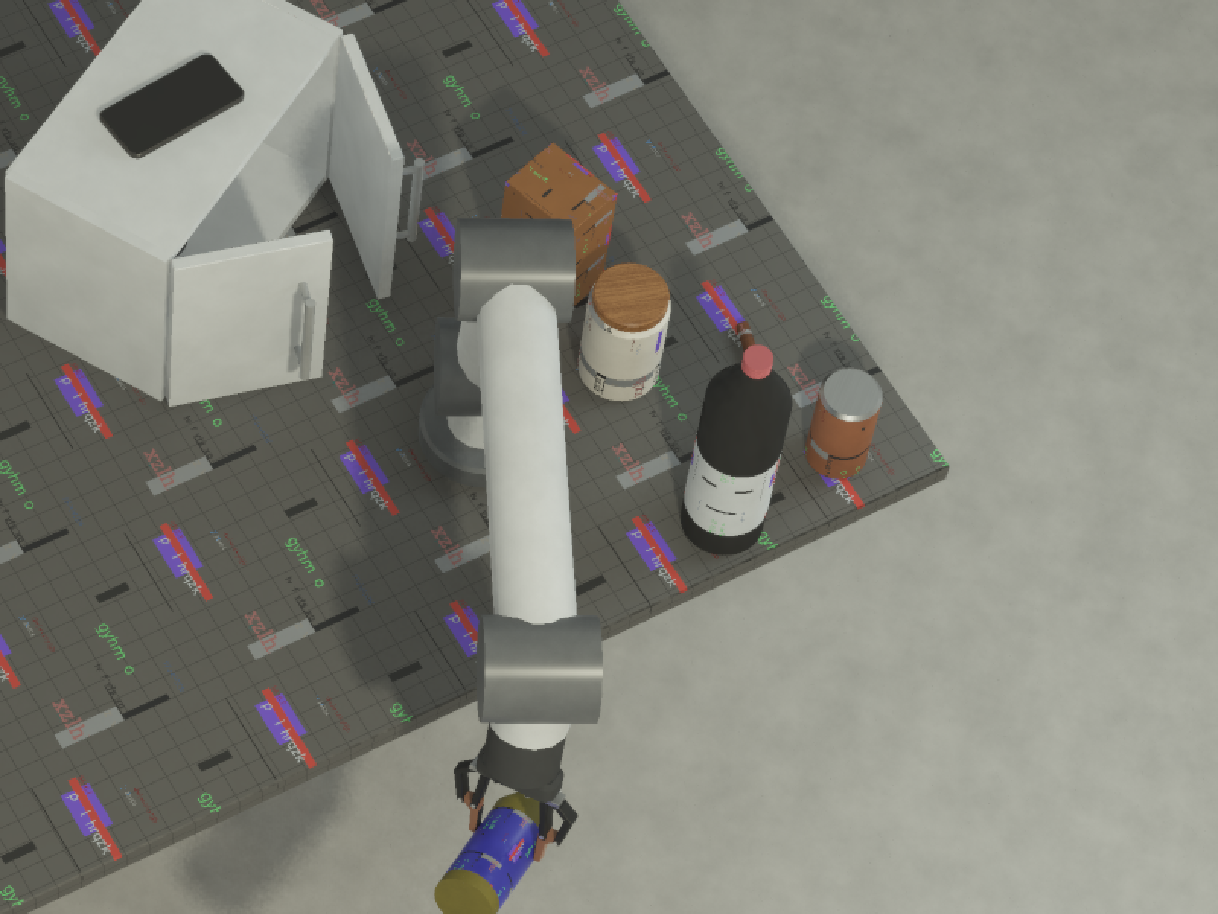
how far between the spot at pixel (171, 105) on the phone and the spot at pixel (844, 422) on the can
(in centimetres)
approximately 76 centimeters
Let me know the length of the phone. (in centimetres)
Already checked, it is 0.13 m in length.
13 centimeters
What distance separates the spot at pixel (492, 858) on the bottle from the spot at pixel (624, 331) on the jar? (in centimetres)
approximately 58 centimeters
